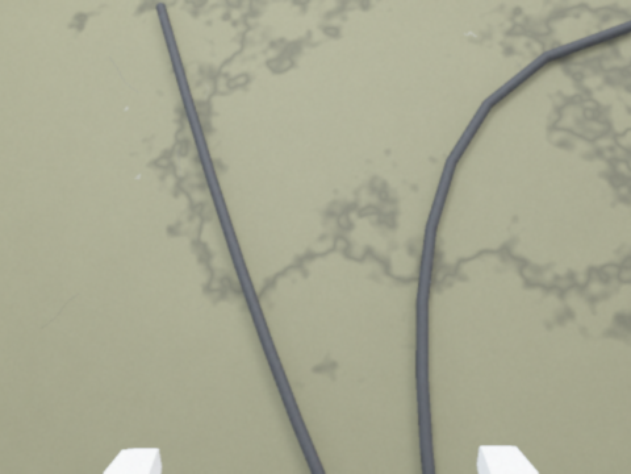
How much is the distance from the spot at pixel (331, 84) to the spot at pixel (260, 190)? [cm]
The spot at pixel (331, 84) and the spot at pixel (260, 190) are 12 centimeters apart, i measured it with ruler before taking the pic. 12 centimeters
